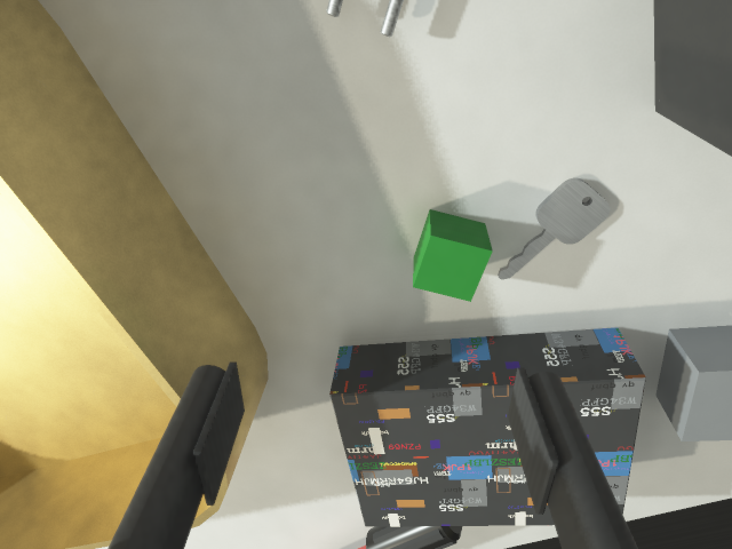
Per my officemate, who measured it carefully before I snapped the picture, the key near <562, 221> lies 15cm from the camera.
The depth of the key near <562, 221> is 15cm.
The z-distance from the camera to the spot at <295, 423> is 21cm.
